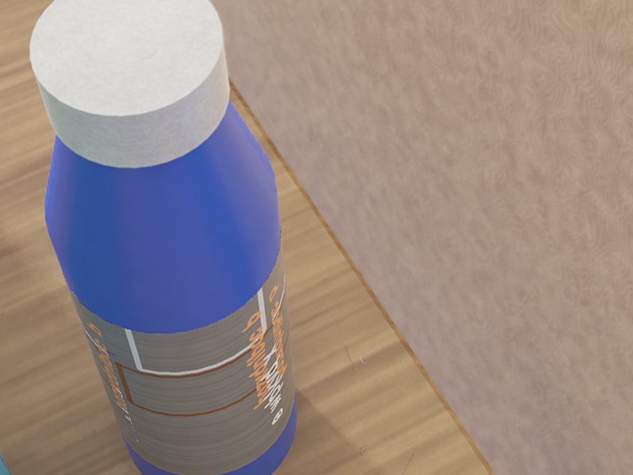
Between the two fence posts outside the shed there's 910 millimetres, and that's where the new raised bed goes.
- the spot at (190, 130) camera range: 200 millimetres
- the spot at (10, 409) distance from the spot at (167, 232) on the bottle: 123 millimetres
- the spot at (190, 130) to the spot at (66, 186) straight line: 29 millimetres
